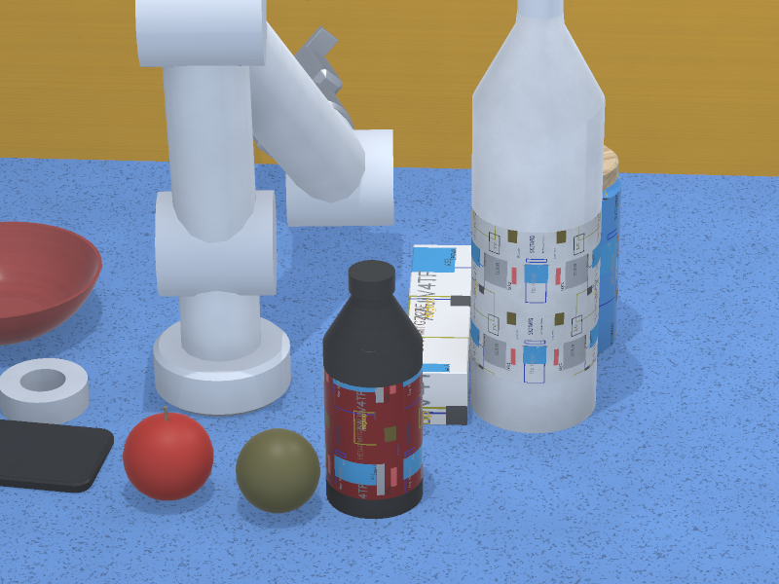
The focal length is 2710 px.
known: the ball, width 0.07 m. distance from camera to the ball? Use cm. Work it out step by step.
Physical size ~ 7.0 cm (given)
Endpoints: (236, 471), (319, 471)
Size in pixels = 319 - 236 = 83 px
Distance from the camera = focal length * physical size / size in pixels = 2710 * 7.0 / 83 = 228.6 cm
